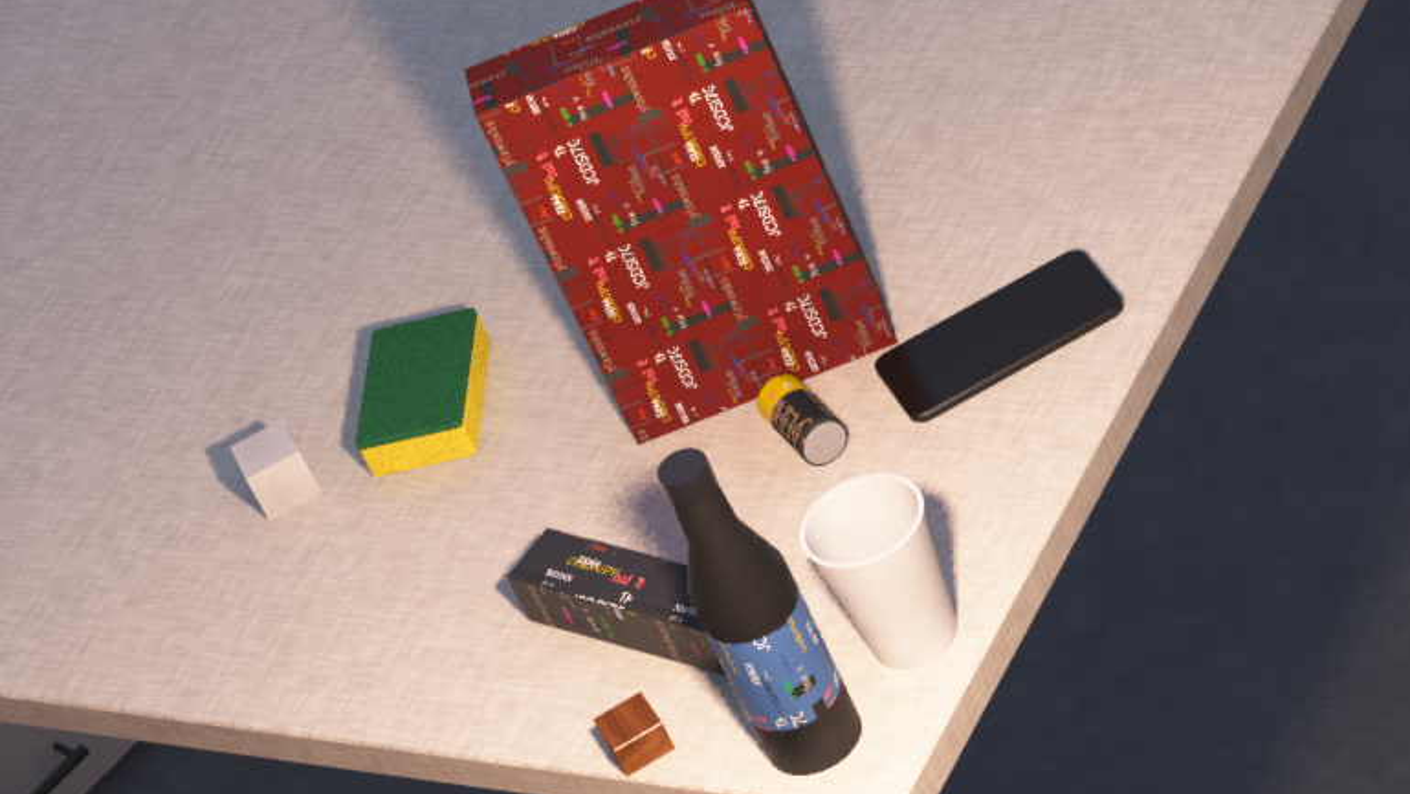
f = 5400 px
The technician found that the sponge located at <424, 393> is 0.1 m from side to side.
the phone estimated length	0.19 m.
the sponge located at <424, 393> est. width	0.1 m.
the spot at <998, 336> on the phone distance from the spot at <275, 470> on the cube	0.59 m.
